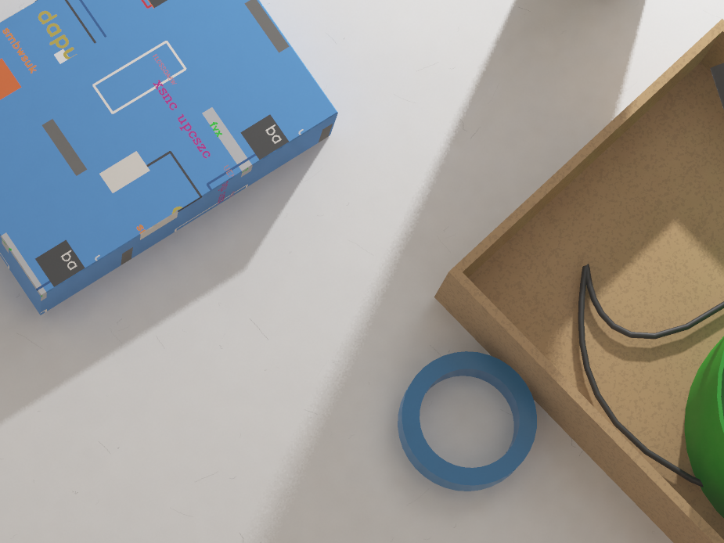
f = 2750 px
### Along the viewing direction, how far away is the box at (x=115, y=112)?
2.06 m

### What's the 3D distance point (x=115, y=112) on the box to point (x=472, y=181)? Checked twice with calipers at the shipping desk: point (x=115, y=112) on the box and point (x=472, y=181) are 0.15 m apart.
0.15 m

